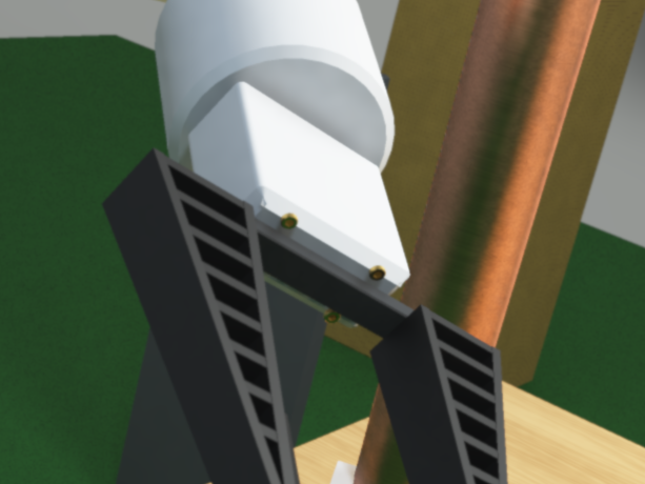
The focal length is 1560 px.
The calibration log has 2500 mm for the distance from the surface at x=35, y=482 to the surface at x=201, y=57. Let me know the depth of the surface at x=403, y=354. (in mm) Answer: 444 mm
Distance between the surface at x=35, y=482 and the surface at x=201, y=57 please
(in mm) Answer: 2500 mm
